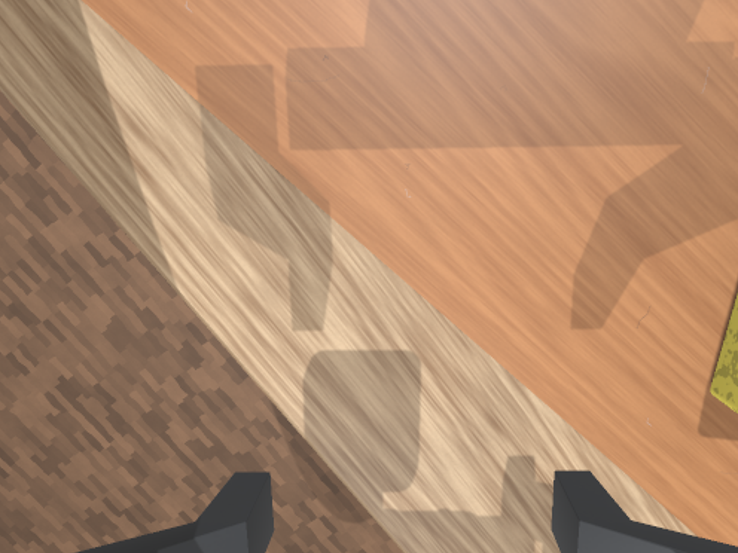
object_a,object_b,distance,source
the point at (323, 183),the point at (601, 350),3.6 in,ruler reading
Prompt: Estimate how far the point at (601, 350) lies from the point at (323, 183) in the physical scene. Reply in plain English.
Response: I get 3.6 in.

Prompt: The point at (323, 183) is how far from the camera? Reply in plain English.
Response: That's 5.8 in.

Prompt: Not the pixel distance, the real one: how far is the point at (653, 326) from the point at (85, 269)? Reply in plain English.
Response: 34.2 in

